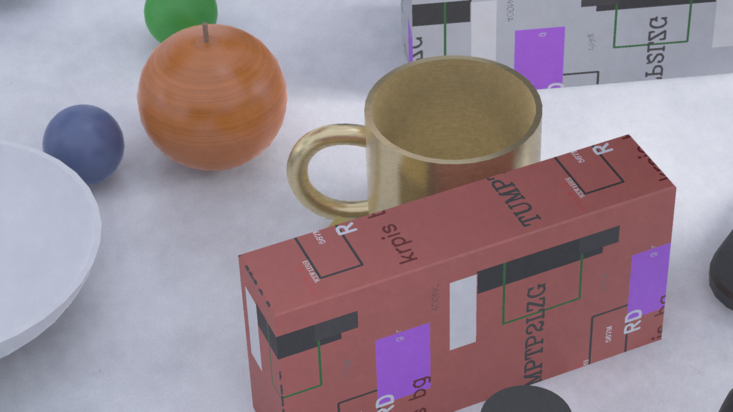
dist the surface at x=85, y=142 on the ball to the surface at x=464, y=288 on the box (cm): 23
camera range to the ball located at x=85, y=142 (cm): 91
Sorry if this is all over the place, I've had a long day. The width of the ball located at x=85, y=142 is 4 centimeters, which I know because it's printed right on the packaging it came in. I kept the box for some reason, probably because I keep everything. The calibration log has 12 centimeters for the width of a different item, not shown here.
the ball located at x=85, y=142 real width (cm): 4
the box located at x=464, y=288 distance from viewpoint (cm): 80
